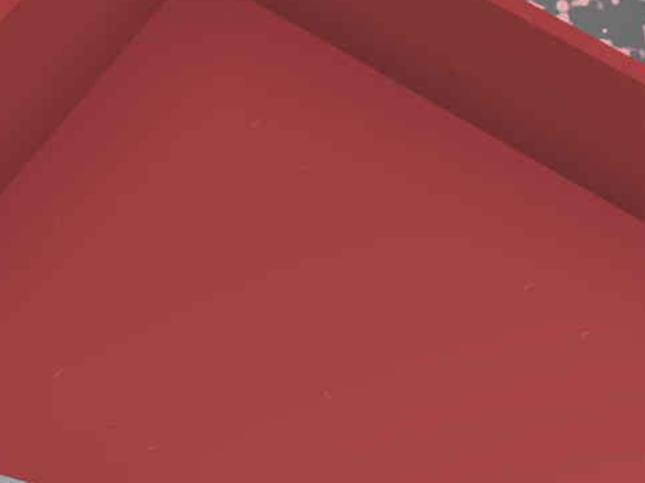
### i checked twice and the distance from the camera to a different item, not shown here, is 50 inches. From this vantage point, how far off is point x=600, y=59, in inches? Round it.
18

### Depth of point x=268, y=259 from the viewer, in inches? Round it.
21

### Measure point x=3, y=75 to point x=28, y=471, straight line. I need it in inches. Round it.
4

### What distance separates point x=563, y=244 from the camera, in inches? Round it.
21

